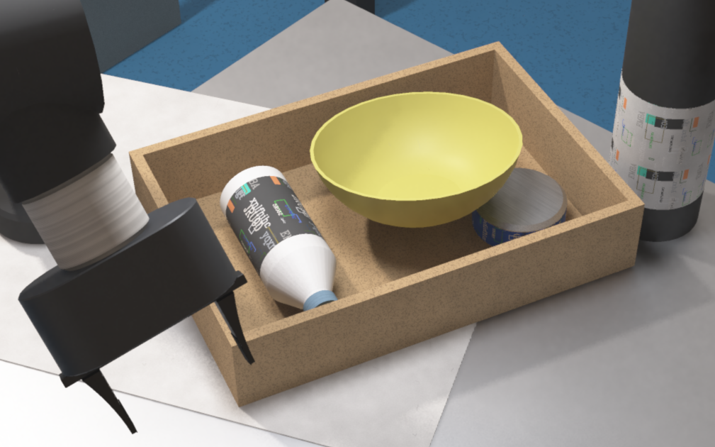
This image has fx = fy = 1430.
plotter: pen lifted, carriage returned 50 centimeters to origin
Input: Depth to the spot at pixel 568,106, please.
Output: 272.5 centimeters
